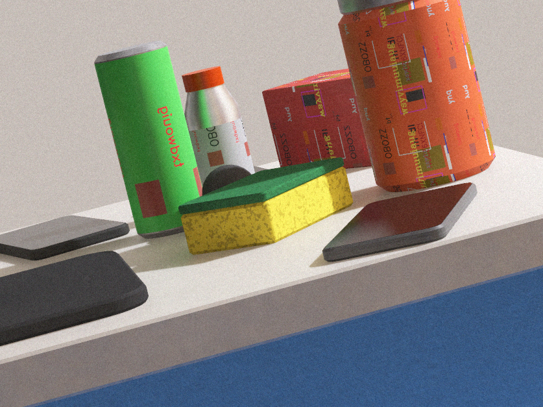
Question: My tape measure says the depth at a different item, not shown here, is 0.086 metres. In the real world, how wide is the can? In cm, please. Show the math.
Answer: Distance ≈ 149.1 cm
Opposite edges: (116, 149), (188, 131)
Apparent span = sqrt((188 - 116)^2 + (149 - 131)^2) = 74 px
Focal length ≈ 2110 px
True span = distance * apparent span / focal length = 149.1 * 74 / 2110 = 5.2 cm
